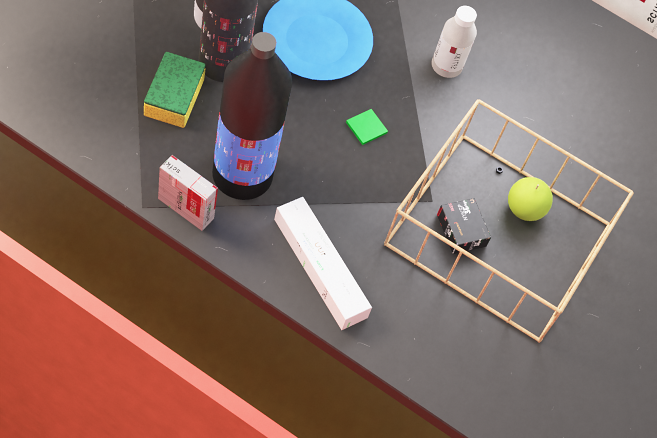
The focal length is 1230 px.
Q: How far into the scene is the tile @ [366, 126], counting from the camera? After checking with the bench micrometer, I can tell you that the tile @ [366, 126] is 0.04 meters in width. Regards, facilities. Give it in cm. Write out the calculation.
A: Physical size = 4.0 cm (your figure)
Endpoints: (355, 135), (378, 118)
Size in pixels = sqrt((378 - 355)^2 + (135 - 118)^2) = 29 px
Distance from the camera = focal length * physical size / size in pixels = 1230 * 4.0 / 29 = 169.7 cm
